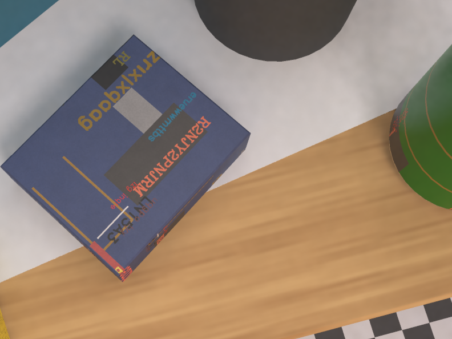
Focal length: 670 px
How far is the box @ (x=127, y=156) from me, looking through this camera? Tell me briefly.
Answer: It's about 0.29 metres away.
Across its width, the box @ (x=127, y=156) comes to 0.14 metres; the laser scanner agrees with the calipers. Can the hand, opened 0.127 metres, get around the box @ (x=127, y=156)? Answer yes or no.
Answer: no
